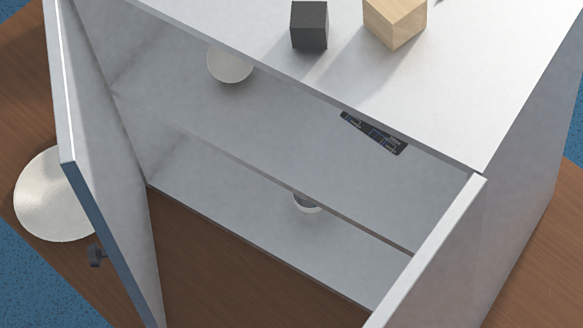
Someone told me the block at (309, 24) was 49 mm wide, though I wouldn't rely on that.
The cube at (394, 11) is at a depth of 1019 mm.
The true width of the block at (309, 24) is 36 mm.
